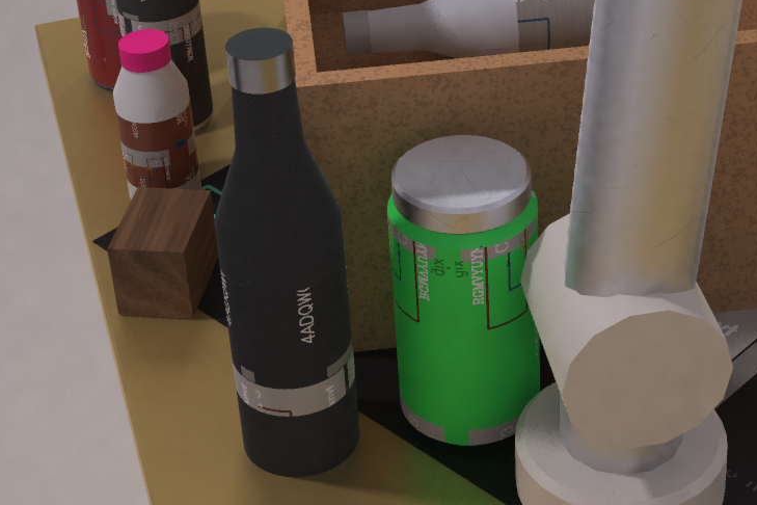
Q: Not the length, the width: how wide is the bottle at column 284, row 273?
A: 5.8 centimeters
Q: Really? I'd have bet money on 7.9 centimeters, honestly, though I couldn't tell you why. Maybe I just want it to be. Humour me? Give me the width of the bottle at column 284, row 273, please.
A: 5.8 centimeters
